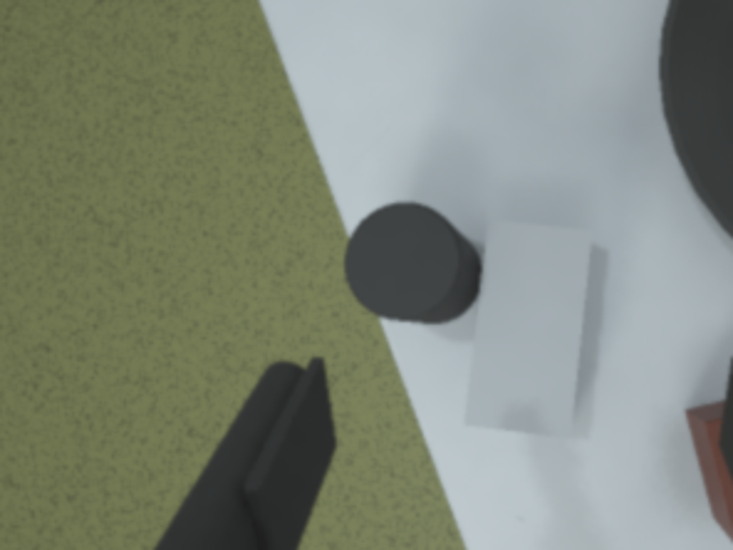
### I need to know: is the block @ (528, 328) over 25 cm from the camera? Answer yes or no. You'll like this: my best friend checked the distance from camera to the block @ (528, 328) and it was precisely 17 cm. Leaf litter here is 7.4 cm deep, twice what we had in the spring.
no

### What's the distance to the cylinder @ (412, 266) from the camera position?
16.3 cm.

